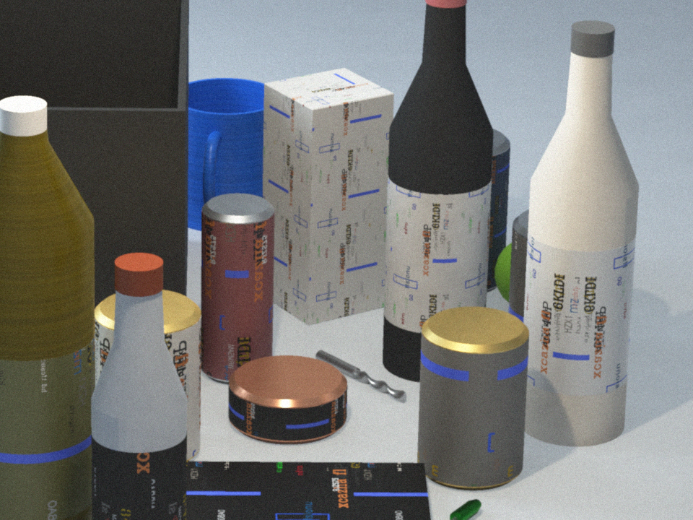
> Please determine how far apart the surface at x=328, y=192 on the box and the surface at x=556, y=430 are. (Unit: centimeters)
28 cm
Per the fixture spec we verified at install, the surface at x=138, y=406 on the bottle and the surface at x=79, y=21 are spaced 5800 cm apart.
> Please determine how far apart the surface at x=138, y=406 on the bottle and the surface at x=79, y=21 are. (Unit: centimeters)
About 63 cm, going by the photo. Is 5800 cm a typo?
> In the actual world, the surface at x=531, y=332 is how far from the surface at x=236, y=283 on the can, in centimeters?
22 cm
